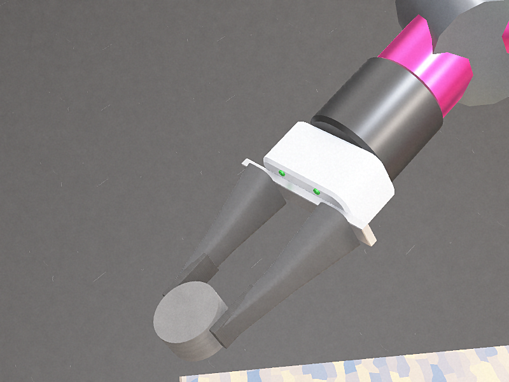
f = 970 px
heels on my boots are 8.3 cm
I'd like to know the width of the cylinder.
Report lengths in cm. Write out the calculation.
Distance from the camera ~ 59.8 cm
Edge pixels: (167, 345), (219, 297)
Apparent span = sqrt((219 - 167)**2 + (345 - 297)**2) = 71 px
Actual span = distance from the camera * apparent span / focal length = 59.8 * 71 / 970 = 4.4 cm
